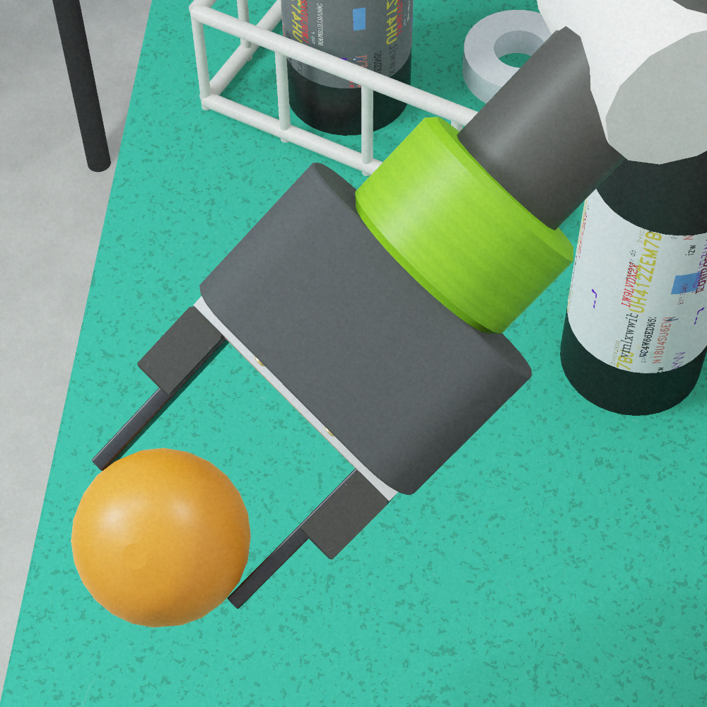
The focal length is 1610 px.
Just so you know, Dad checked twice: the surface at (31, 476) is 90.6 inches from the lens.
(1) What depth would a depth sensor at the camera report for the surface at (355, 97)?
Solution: 50.6 inches
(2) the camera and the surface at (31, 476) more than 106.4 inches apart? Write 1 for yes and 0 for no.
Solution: 0
